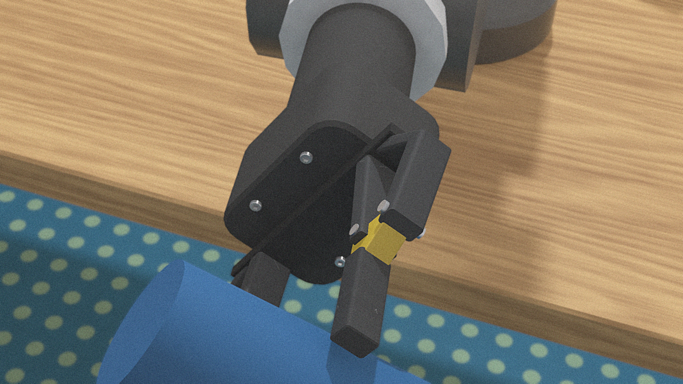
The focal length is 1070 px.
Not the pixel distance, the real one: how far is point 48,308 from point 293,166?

144.8 centimeters

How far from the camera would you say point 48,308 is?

176.6 centimeters

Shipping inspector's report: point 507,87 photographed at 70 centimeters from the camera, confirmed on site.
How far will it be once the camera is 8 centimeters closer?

62 centimeters

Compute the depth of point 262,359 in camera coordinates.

31.8 centimeters

